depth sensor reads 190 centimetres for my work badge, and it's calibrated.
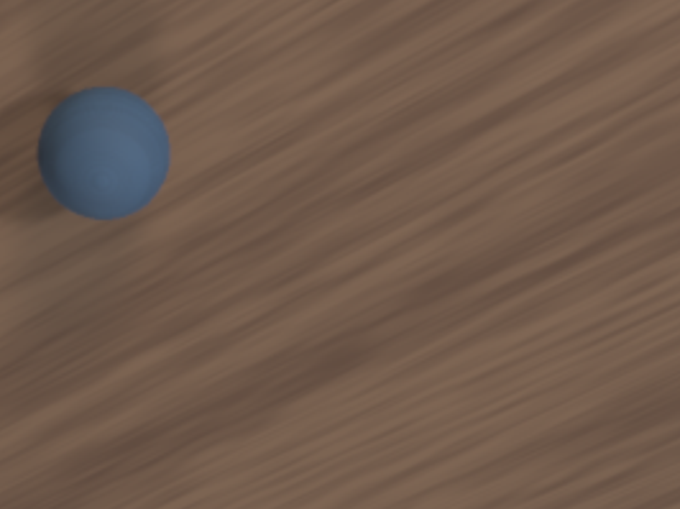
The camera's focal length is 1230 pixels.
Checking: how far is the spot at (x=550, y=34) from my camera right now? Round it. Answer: around 39 centimetres
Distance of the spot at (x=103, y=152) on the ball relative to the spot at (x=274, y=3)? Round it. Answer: around 7 centimetres
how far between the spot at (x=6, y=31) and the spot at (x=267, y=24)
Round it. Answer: around 8 centimetres
